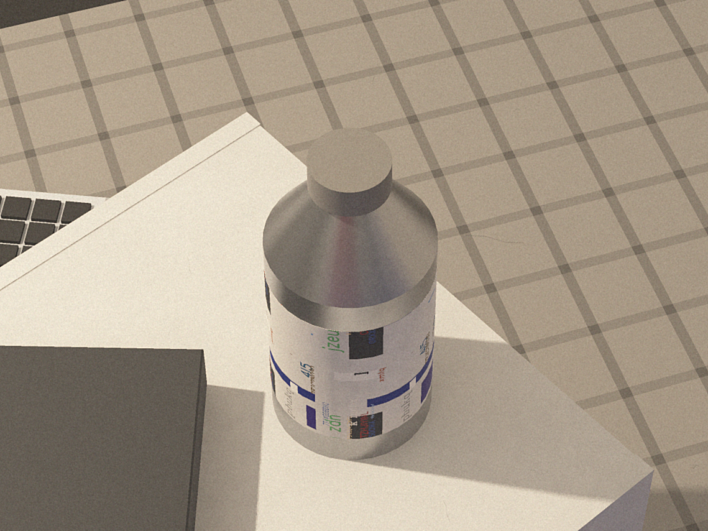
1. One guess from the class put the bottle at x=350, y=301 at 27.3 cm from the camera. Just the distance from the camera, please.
74.2 cm.
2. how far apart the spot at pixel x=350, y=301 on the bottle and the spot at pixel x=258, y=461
10.7 cm.
